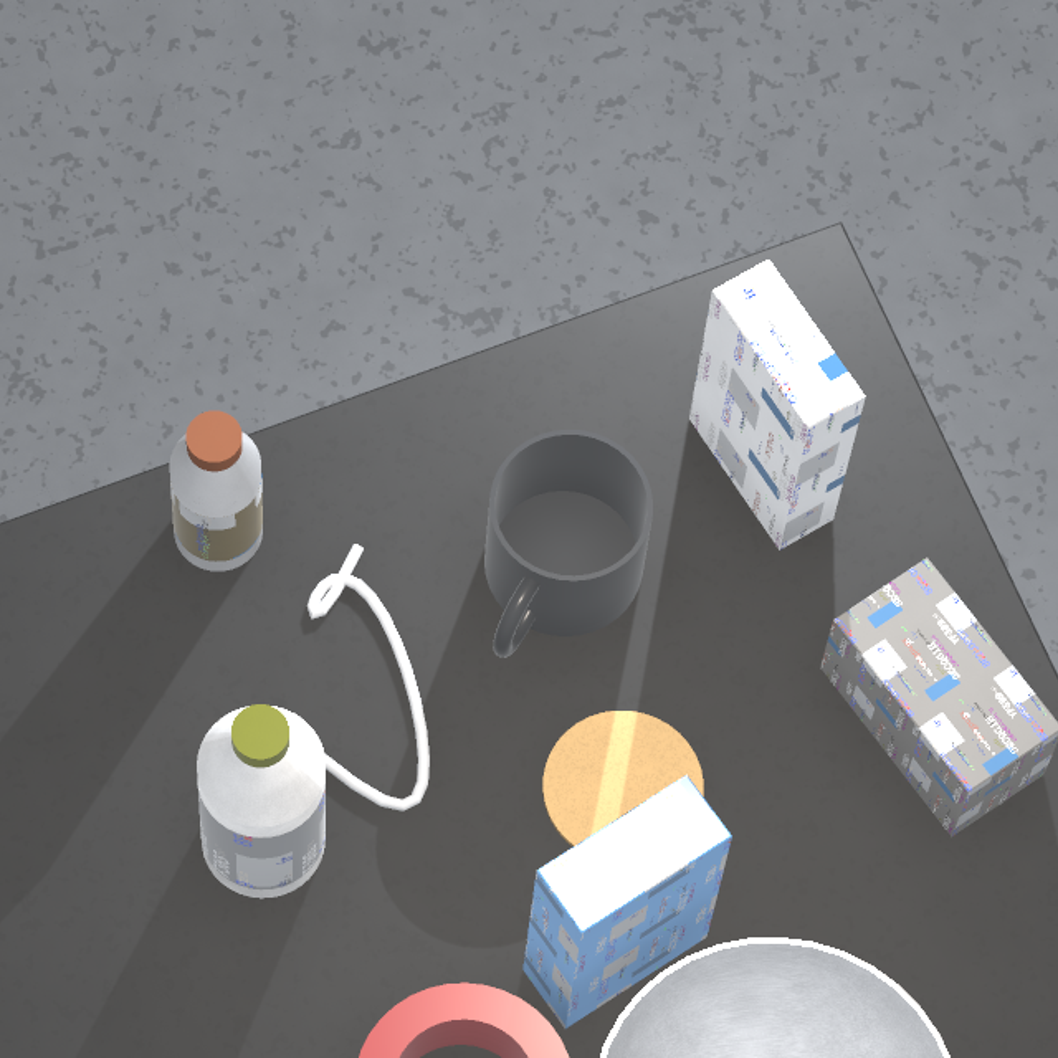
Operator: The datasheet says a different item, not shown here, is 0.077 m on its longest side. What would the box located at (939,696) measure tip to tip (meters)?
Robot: The true length of the box located at (939,696), not its pixel size, is 0.13 m.
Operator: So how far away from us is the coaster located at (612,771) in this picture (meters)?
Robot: The coaster located at (612,771) has a depth from the camera of 2.68 m.
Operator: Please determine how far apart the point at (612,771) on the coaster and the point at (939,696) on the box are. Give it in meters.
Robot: In the real scene, the point at (612,771) on the coaster and the point at (939,696) on the box are separated by 0.19 m, point to point.
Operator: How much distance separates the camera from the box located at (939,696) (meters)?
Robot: Seen from the camera, the box located at (939,696) lies at a depth of 2.62 m.
